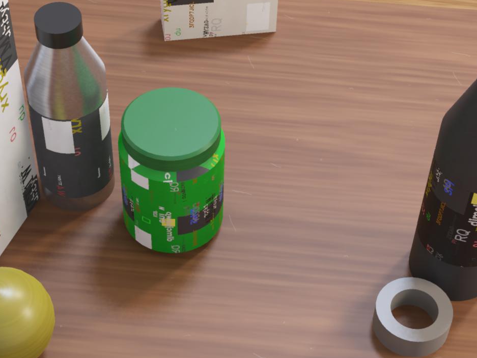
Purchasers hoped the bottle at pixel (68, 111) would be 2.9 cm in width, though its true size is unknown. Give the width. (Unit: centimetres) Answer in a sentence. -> The bottle at pixel (68, 111) has a width of 5.3 cm.
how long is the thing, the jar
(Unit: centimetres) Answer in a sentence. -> The overall length of the jar works out to 11.6 cm.
